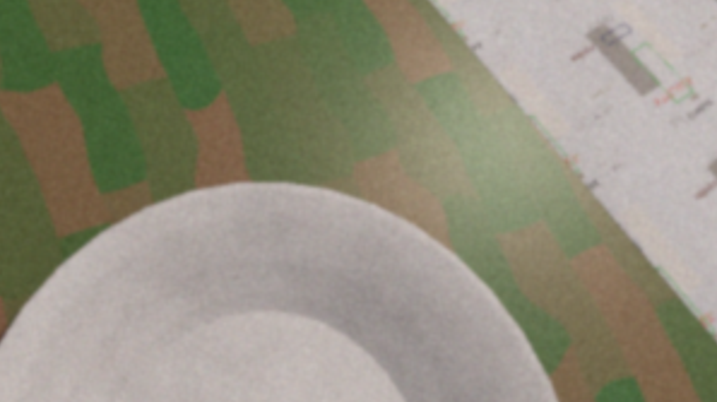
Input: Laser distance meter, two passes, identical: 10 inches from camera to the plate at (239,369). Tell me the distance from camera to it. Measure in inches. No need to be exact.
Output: 10 inches
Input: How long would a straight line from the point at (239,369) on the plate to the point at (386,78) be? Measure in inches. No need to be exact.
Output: 6 inches
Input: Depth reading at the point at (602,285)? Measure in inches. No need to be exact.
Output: 12 inches
